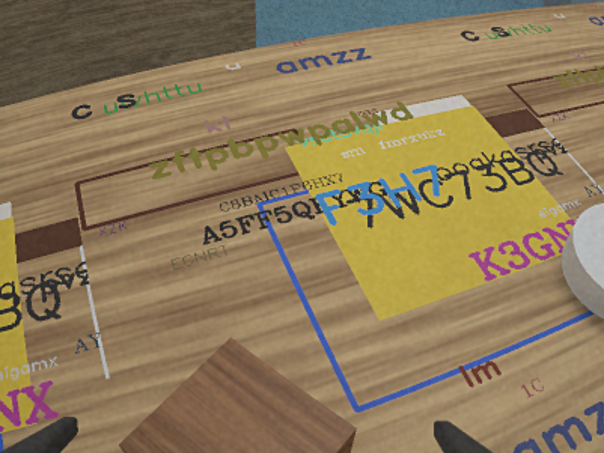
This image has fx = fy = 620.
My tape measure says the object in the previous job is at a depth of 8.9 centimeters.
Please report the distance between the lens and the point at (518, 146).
23.8 centimeters from the camera.
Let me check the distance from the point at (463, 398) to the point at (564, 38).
approx 22.2 centimeters
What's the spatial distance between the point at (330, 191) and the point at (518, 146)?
Estimated: 8.2 centimeters.
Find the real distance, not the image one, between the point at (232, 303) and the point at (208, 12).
The distance is about 152.4 centimeters.
